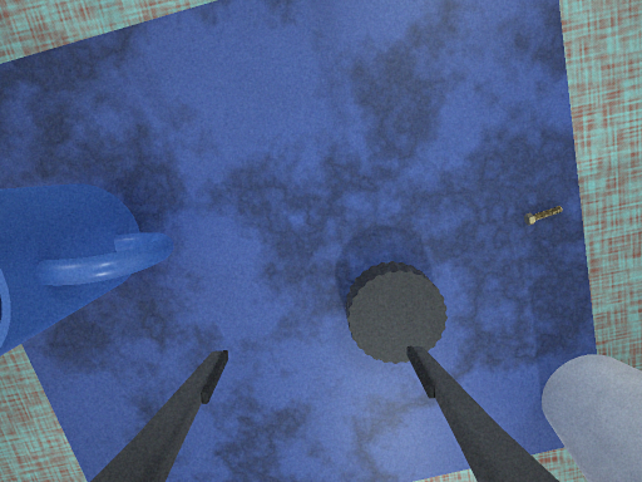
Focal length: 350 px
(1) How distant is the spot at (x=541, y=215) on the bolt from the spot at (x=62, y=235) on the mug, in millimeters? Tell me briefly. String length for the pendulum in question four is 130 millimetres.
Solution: Around 244 millimetres, point to point.
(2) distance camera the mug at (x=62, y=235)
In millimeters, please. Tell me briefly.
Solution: Depth: 150 millimetres.
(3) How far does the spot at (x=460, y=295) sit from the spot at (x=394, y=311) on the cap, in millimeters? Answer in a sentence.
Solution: That's roughly 50 millimetres.
